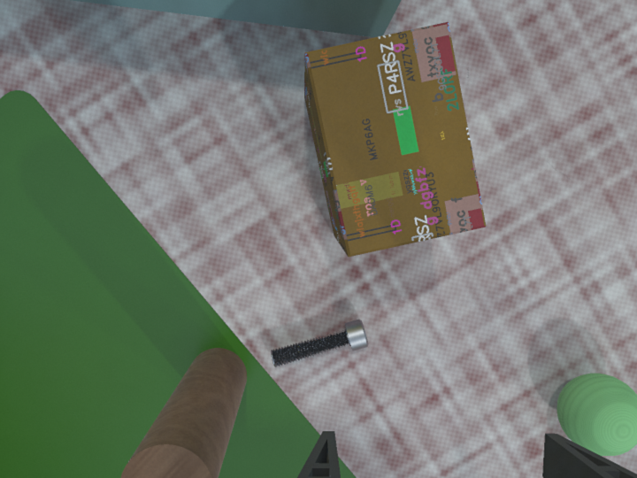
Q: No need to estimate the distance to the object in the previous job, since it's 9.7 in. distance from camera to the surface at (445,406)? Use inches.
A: Approx. 9.3 in
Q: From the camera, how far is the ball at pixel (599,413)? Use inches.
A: Approx. 8.2 in
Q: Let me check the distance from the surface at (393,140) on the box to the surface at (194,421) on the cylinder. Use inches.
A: Approx. 4.1 in
